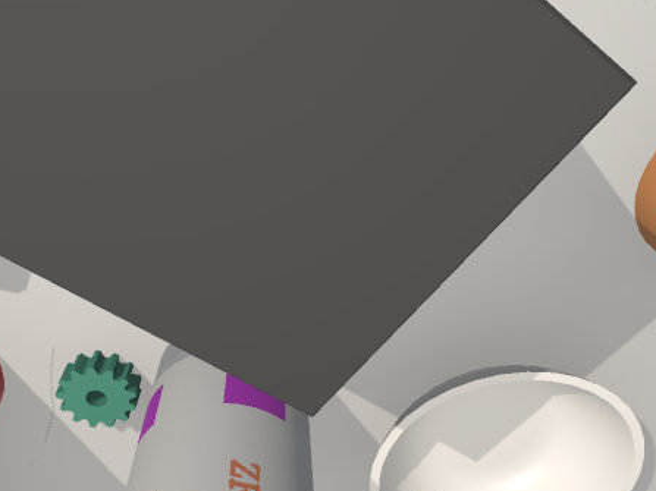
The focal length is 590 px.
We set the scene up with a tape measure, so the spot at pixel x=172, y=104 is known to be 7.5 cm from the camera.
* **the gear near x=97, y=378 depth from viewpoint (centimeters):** 16.5
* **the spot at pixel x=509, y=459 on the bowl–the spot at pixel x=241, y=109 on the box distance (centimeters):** 16.5
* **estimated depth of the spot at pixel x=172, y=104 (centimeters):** 7.5
